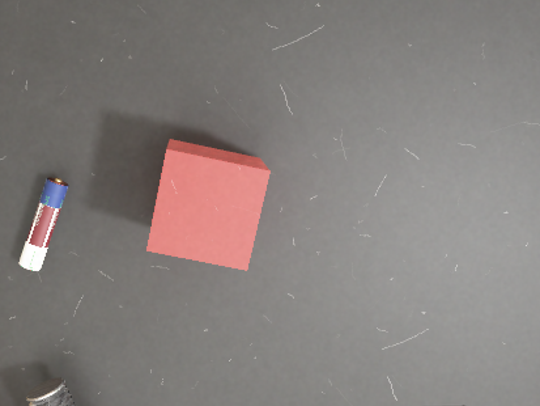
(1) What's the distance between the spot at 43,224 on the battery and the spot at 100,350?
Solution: Roughly 72 mm.
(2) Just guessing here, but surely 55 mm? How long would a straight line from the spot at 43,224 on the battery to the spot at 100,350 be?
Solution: About 72 mm apart.
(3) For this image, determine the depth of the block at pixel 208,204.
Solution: It's about 287 mm away.
